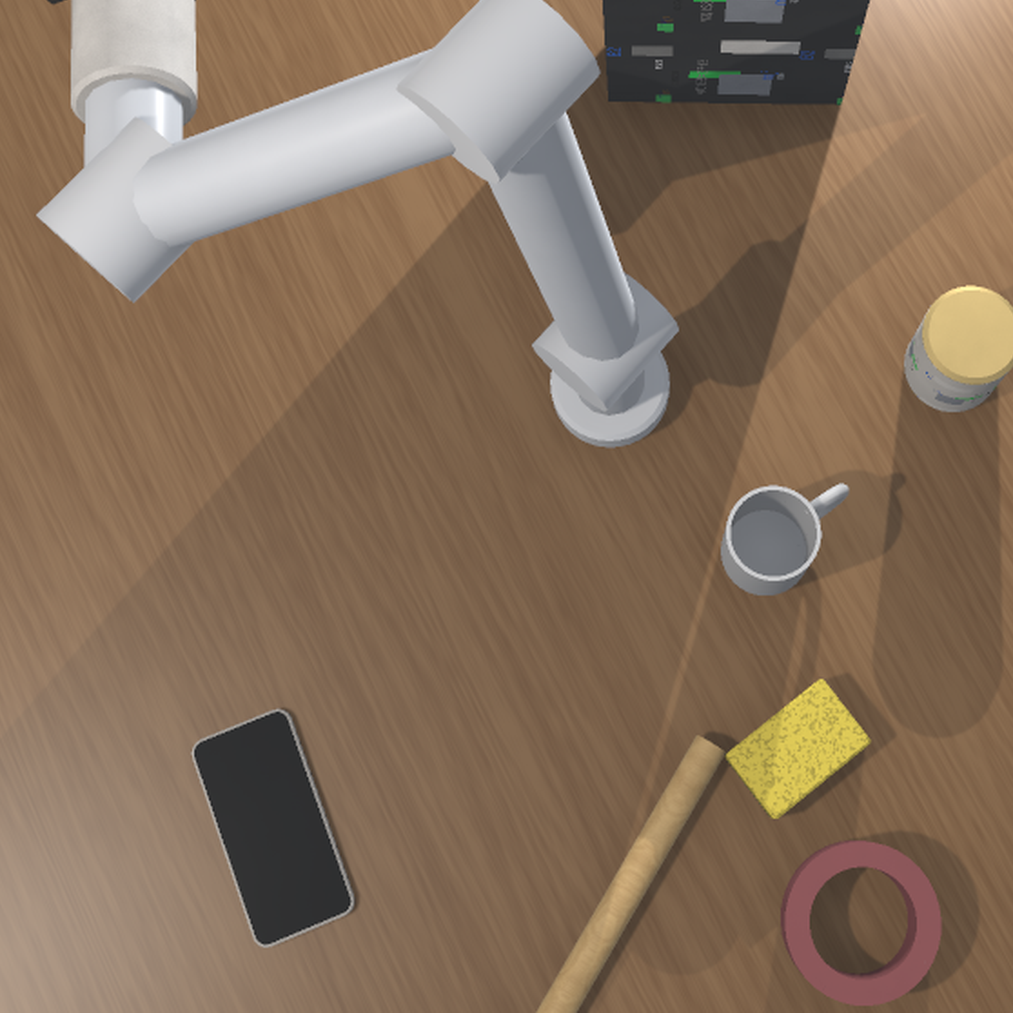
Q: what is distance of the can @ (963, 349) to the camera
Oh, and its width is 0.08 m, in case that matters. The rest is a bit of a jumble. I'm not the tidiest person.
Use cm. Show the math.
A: Real span ~ 8.0 cm (your figure)
Edges: (922, 322), (1002, 375)
Span in pixels = sqrt((1002 - 922)**2 + (375 - 322)**2) = 96 px
Focal length ~ 1900 px
Distance from the camera = focal length * real span / span in pixels = 1900 * 8.0 / 96 = 158.3 cm
